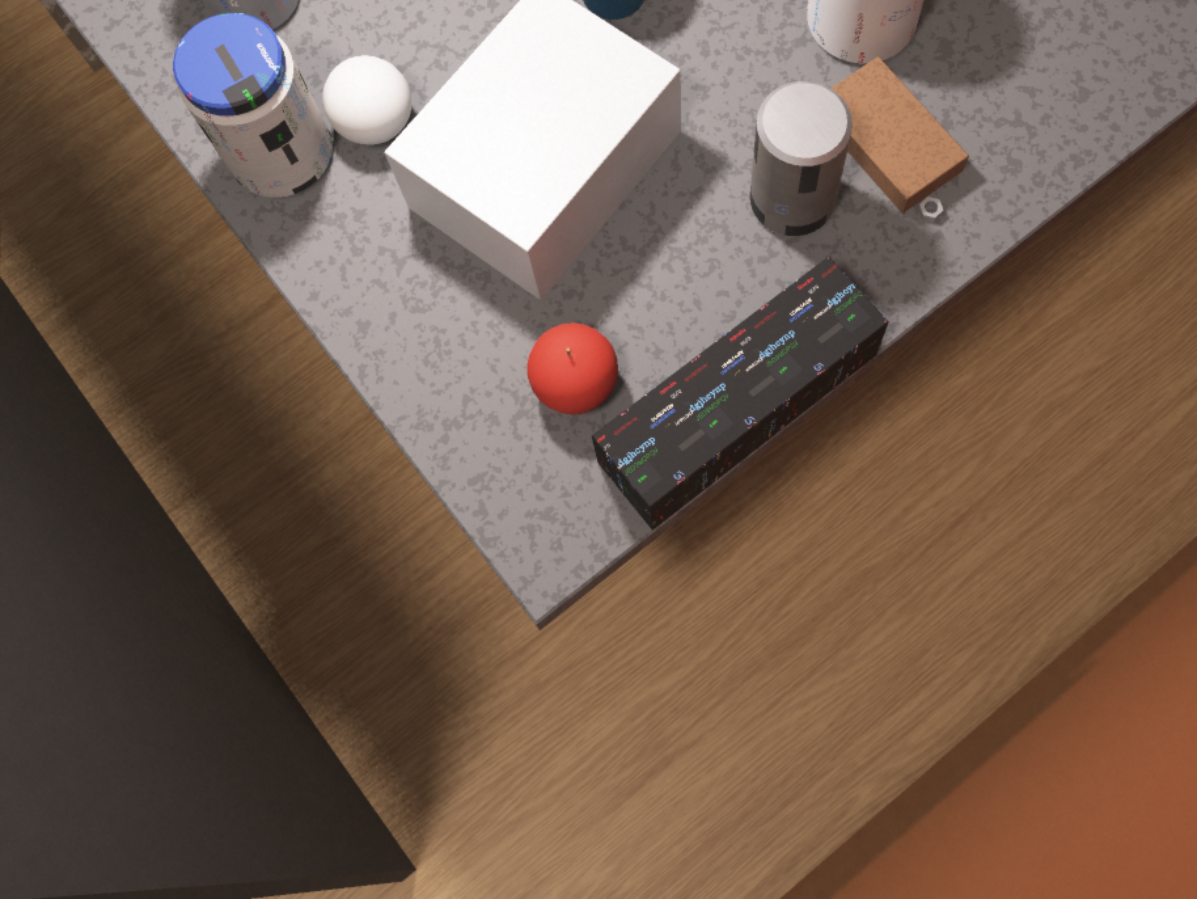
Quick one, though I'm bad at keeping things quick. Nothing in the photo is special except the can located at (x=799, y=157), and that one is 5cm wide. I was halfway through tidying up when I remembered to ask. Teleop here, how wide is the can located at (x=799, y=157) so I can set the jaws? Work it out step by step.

Real size = 5.0 cm (your figure)
Answer: 5.0 cm
